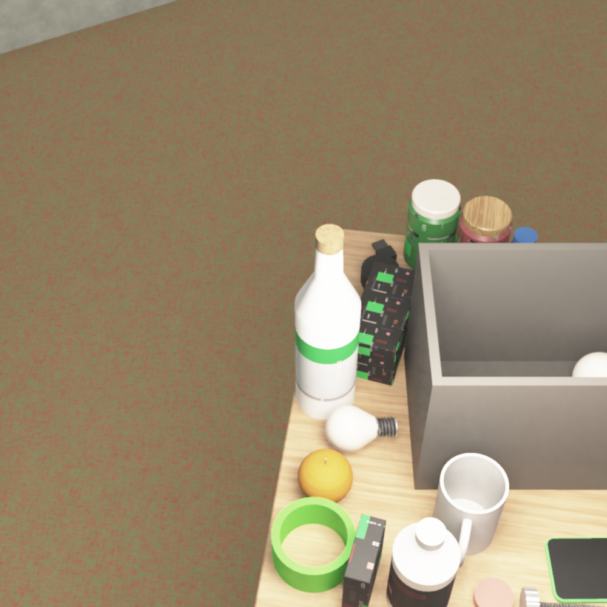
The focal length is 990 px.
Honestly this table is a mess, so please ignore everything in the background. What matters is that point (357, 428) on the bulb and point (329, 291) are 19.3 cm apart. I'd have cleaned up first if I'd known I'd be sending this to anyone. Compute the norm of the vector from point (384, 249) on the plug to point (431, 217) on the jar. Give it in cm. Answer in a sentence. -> It comes to 12.2 cm.
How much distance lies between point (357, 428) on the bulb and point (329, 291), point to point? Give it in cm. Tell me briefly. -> 19.3 cm
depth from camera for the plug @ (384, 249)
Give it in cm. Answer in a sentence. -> That's 142.4 cm.
